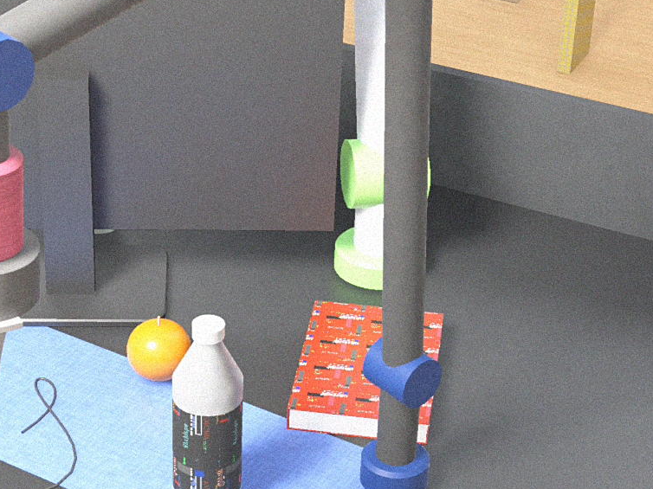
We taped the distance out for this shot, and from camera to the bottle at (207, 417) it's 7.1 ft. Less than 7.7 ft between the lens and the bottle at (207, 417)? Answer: Yes
